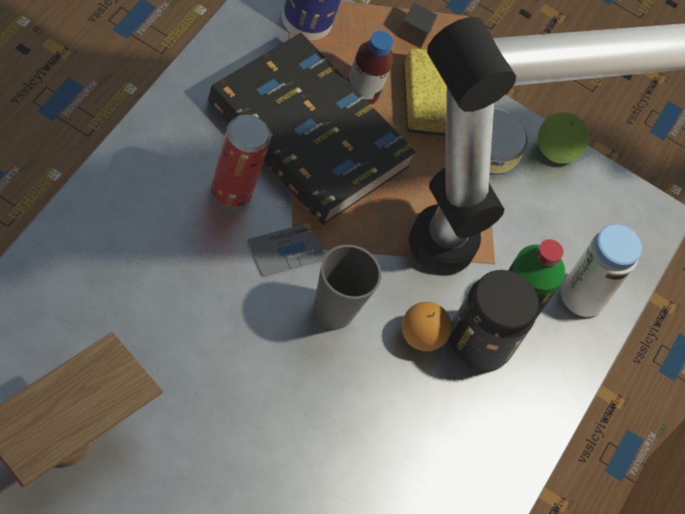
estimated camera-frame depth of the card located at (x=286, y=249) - 2.04 metres
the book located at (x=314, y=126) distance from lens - 2.1 metres
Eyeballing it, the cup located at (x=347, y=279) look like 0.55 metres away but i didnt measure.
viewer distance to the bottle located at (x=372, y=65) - 2.1 metres
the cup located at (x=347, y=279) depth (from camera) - 1.99 metres
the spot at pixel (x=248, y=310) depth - 1.99 metres
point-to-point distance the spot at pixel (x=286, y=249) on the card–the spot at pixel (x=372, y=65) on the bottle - 0.27 metres
